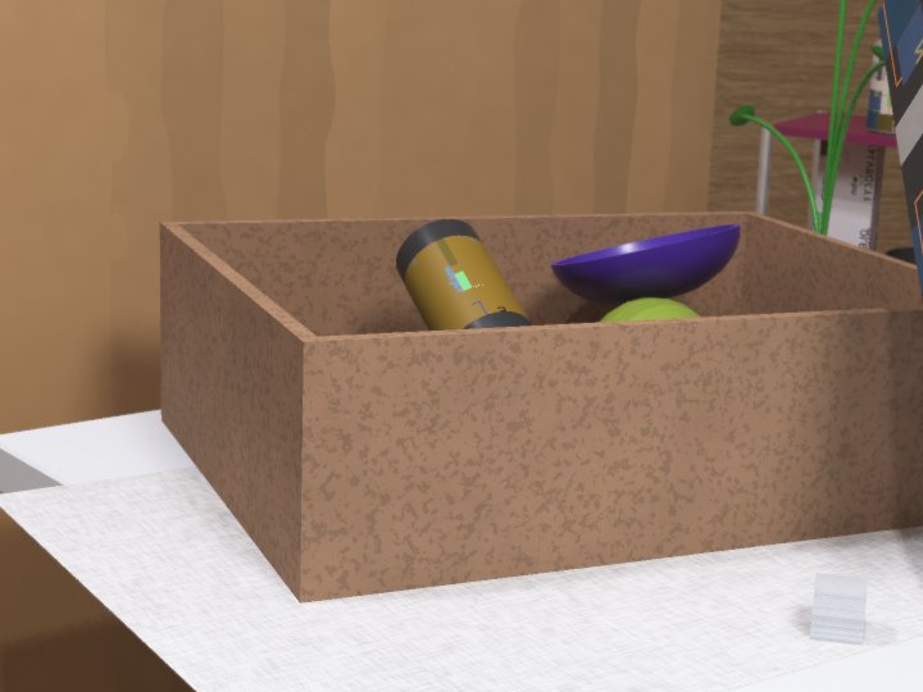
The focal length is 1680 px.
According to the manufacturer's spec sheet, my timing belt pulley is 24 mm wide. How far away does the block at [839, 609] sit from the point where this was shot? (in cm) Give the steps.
Real size ≈ 2.2 cm
Endpoints: (813, 606), (864, 611)
Size in the image = √((864 − 813)² + (611 − 606)²) = 51 px
Depth = focal length × real size ÷ size in the image = 1680 × 2.2 ÷ 51 = 72.5 cm
